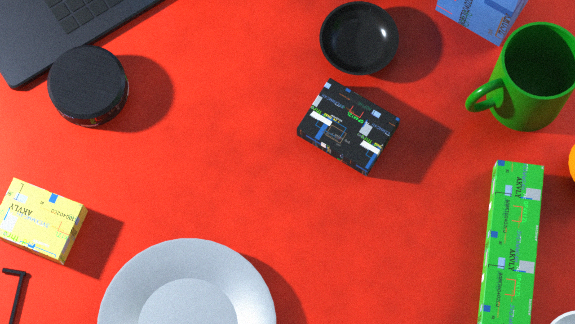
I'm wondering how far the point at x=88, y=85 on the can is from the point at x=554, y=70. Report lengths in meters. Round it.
0.5 m
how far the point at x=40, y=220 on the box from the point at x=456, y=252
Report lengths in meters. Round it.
0.4 m
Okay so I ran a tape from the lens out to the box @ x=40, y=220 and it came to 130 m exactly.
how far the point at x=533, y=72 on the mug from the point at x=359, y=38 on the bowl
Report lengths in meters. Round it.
0.2 m
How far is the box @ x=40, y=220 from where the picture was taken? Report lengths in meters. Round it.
That 130 m doesn't fit this picture. I'd estimate 1.3 m.
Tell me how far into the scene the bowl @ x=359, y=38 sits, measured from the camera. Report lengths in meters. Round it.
1.3 m
